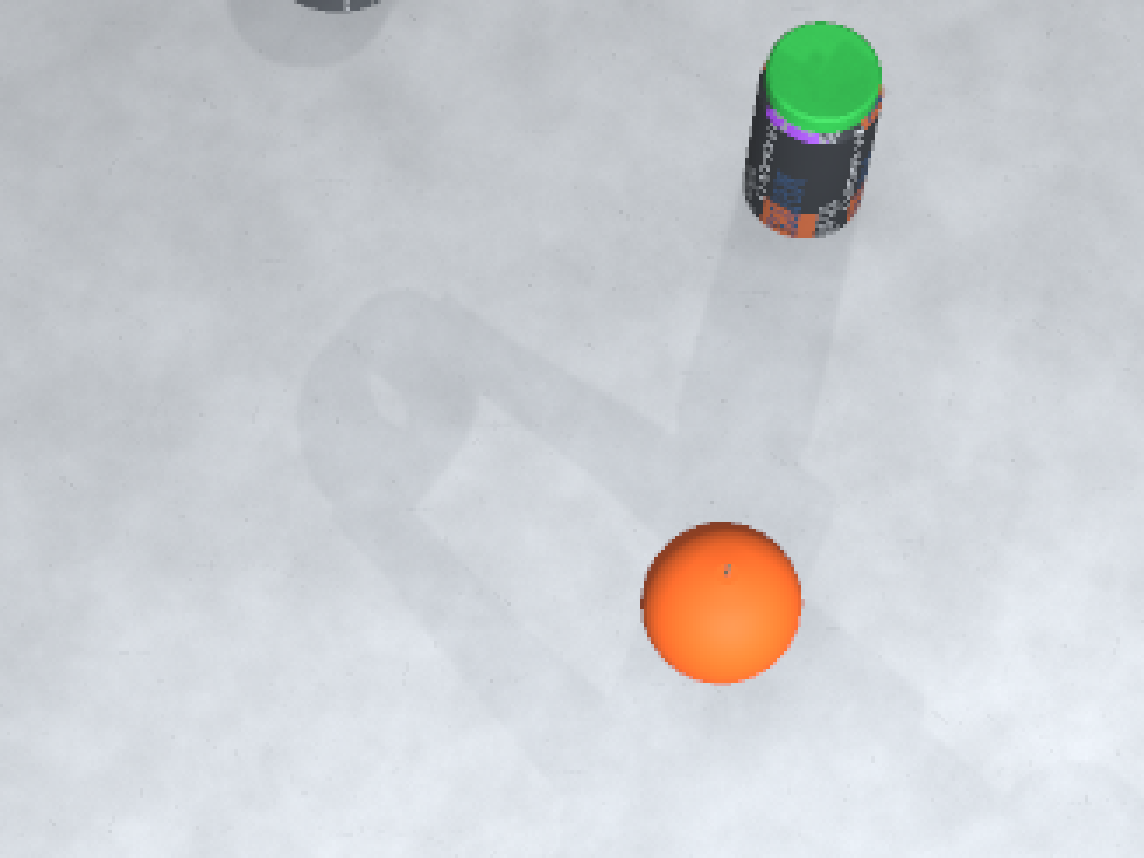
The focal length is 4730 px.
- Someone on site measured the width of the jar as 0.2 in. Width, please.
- Roughly 0.2 feet. The 0.2 in figure must have the wrong number or unit.
